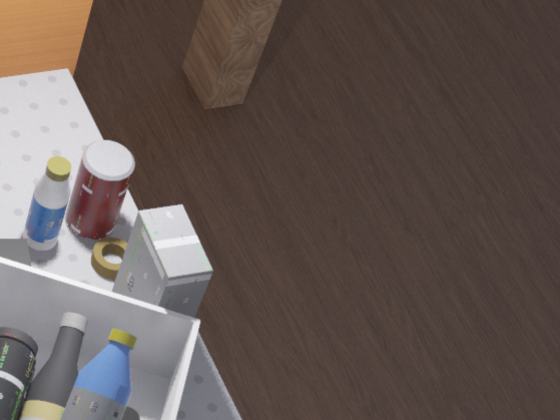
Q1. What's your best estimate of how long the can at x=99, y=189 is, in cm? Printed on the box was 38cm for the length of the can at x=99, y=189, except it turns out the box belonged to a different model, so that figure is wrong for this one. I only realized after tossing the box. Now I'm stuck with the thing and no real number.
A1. approximately 13cm

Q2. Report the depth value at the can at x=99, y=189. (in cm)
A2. approximately 218cm

